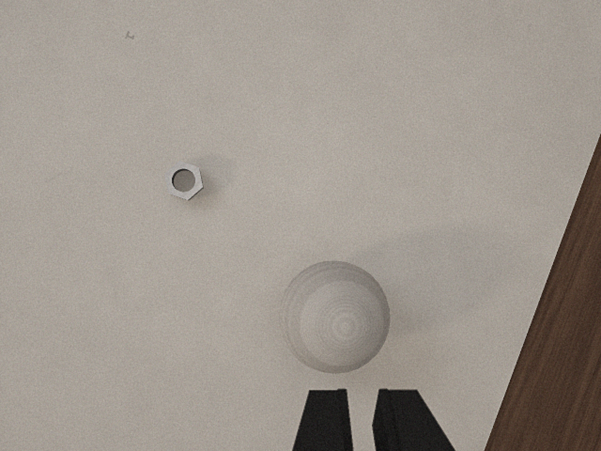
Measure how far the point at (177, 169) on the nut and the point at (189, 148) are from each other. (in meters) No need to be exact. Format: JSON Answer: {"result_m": 0.01}
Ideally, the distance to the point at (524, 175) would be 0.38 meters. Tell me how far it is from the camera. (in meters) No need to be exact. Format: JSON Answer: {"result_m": 0.22}
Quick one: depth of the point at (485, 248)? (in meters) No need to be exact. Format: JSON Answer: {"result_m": 0.22}
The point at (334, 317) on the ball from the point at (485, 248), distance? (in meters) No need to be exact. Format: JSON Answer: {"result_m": 0.08}
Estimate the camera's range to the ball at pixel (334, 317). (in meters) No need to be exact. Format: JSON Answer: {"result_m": 0.17}
